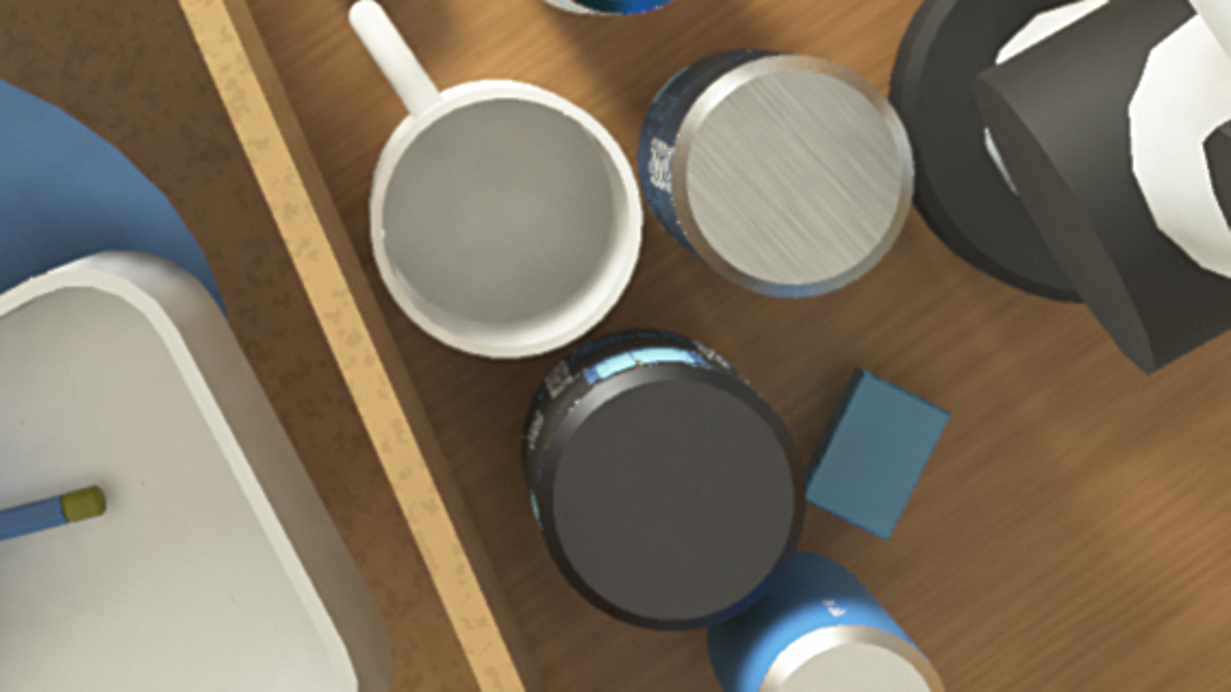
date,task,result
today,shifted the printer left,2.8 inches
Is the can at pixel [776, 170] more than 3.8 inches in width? No
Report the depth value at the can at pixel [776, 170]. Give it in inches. 36.9
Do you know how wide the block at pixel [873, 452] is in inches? 1.2
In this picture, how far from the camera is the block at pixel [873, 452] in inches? 41.1
